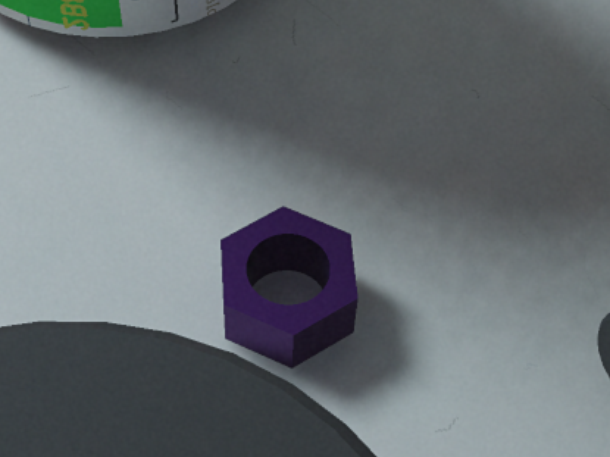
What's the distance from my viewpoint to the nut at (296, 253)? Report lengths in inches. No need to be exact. Roughly 10 in
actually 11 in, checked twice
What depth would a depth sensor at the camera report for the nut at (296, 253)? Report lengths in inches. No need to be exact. 11 in
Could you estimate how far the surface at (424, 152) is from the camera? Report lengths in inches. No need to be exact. Roughly 12 in
